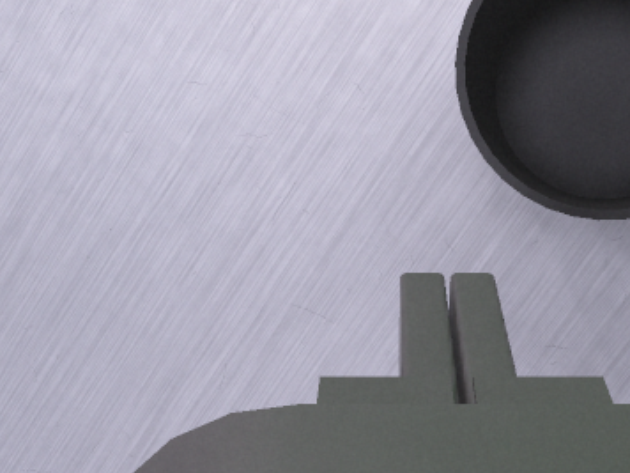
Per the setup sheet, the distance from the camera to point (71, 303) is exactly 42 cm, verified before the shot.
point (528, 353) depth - 35.7 cm
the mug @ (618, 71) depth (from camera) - 33.4 cm
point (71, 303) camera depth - 42 cm
